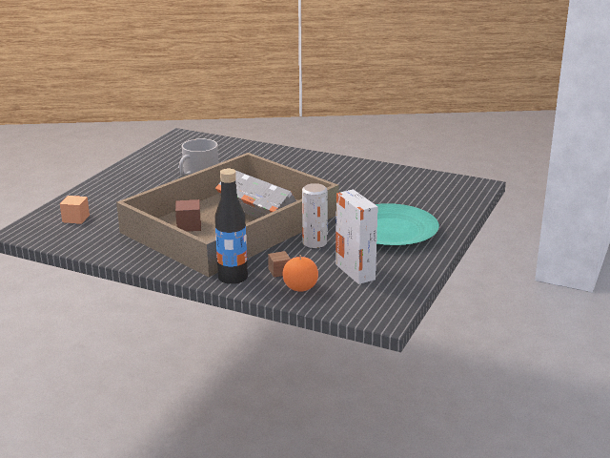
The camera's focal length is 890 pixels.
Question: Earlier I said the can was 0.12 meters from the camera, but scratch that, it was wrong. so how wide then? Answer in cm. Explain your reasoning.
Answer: Depth ≈ 188.5 cm
Endpoints: (302, 216), (326, 216)
Span in the image = 326 − 302 = 24 px
Real span = depth × span in the image ÷ focal length = 188.5 × 24 ÷ 890 = 5.1 cm
